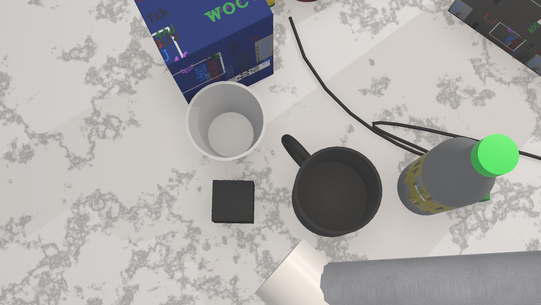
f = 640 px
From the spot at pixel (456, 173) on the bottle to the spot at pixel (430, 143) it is 0.185 m.
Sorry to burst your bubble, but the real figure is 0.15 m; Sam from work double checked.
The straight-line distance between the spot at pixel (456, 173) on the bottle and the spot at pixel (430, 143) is 0.15 m.
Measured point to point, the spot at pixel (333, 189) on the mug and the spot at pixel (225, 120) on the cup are 0.113 m apart.
